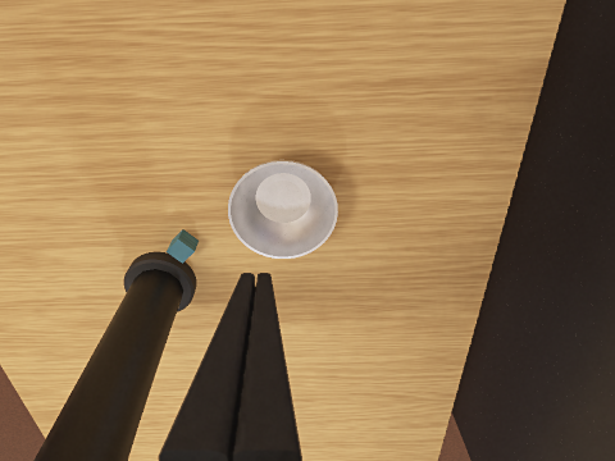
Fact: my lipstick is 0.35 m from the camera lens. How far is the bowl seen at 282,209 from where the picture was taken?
0.452 m
